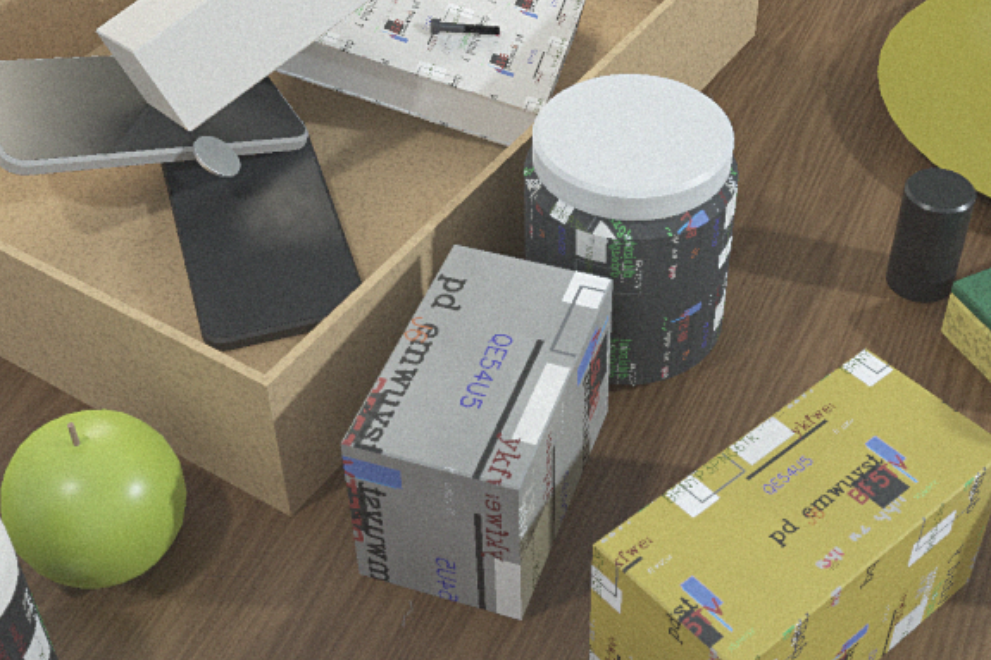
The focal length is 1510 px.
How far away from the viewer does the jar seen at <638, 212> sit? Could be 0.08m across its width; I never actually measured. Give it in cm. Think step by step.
Real size ≈ 8.2 cm
Edges: (526, 229), (731, 229)
Apparent size = 731 - 526 = 205 px
Depth = focal length · real size / apparent size = 1510 · 8.2 / 205 = 60.4 cm
